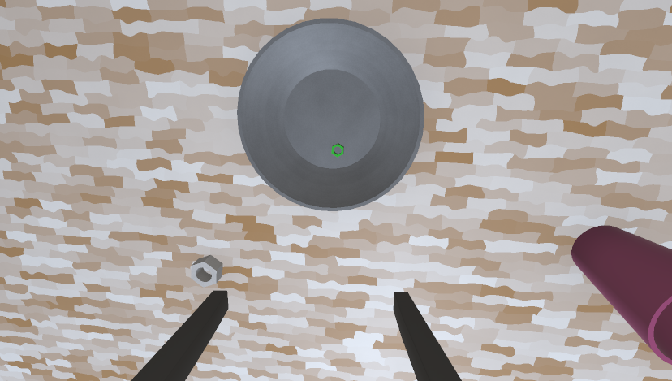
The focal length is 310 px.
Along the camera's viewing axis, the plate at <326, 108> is 0.251m out.
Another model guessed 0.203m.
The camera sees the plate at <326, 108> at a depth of 0.251m.
